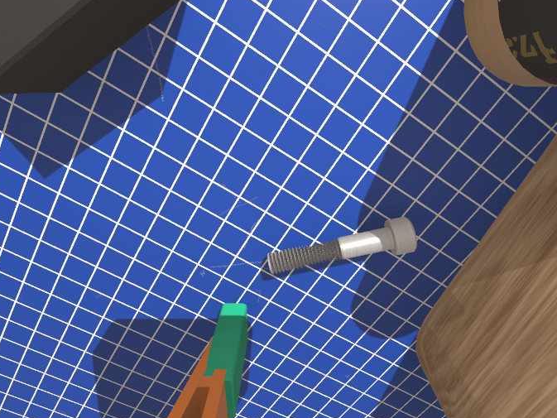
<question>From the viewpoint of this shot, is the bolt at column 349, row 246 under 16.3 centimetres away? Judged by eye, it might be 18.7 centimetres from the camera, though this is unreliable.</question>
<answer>Yep.</answer>
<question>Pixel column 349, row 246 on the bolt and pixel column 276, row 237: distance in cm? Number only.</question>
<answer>2.7</answer>
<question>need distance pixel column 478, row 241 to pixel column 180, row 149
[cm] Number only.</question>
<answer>11.2</answer>
